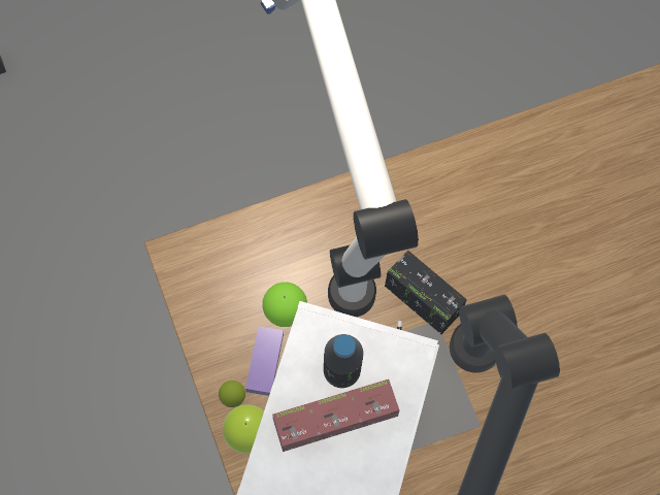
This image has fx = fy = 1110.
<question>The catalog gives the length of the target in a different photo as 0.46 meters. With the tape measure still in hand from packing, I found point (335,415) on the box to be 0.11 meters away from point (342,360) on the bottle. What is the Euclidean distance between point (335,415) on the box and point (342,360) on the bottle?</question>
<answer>That's given as 0.11 meters.</answer>
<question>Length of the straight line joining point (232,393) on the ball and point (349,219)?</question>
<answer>0.48 meters</answer>
